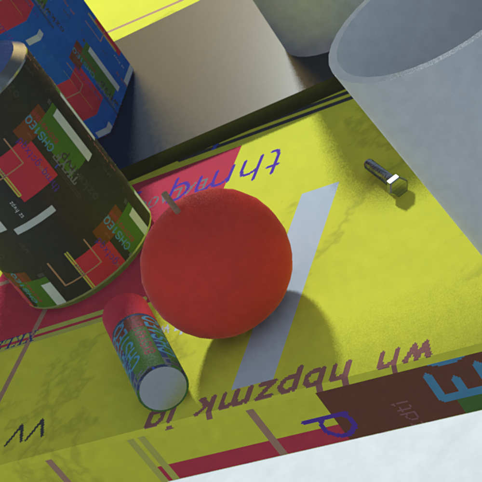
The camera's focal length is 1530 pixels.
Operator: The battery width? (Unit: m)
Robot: 0.02
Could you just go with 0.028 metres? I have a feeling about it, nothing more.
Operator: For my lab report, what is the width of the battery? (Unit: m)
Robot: 0.02
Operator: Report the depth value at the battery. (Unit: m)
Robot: 0.603
